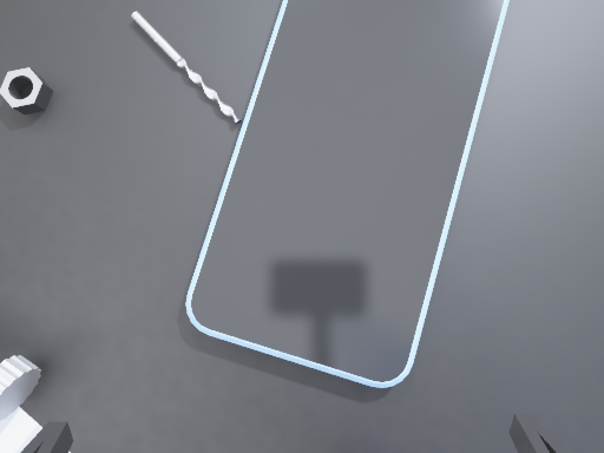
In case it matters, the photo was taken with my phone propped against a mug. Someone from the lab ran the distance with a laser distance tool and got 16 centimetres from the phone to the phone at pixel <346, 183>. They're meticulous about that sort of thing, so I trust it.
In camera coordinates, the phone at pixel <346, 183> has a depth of 16 centimetres.
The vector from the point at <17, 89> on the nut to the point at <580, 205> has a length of 21.2 centimetres.
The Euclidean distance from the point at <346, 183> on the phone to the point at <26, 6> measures 14.5 centimetres.
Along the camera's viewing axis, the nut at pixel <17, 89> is 17.5 centimetres out.
